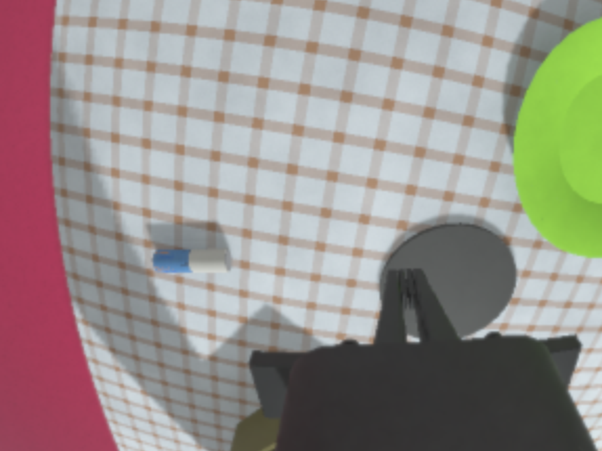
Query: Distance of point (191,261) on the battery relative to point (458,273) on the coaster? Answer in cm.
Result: 16.3 centimeters.
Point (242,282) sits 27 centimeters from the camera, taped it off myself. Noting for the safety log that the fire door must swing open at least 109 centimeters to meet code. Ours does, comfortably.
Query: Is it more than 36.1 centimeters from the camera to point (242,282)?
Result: No.
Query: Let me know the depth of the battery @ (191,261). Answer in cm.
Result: 25.2 centimeters.
